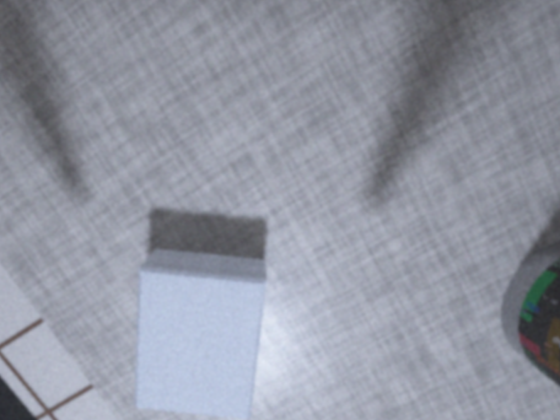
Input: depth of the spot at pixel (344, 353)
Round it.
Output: Depth: 22 cm.
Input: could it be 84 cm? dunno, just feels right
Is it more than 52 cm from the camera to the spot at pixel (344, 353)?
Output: no
